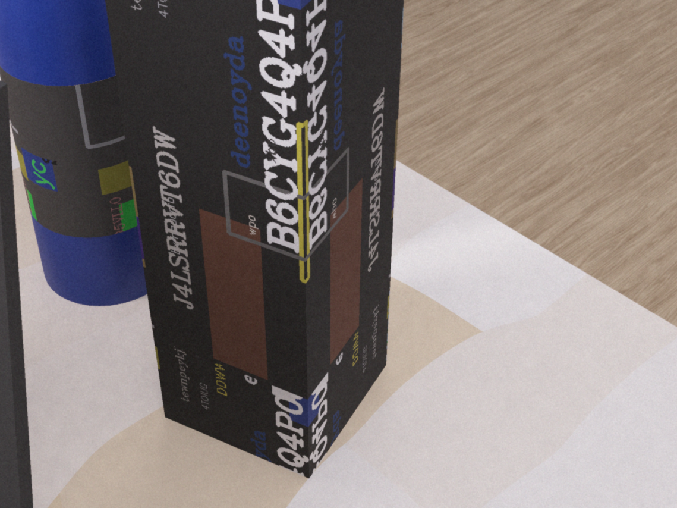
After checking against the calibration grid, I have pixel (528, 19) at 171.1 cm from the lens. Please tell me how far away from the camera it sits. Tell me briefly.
Measured from the camera, pixel (528, 19) is 171.1 cm away.
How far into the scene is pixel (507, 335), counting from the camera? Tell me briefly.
Relative to the camera, pixel (507, 335) sits at a depth of 35 cm.
